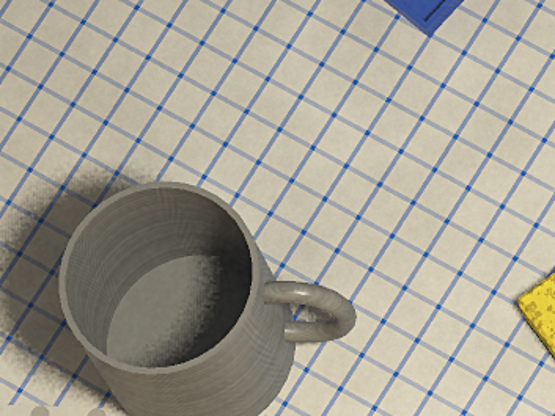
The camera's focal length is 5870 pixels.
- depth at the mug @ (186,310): 2.73 metres
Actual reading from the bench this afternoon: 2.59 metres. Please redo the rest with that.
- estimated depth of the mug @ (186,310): 2.59 metres
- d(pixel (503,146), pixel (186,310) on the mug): 0.16 metres
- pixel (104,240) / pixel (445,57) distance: 0.19 metres
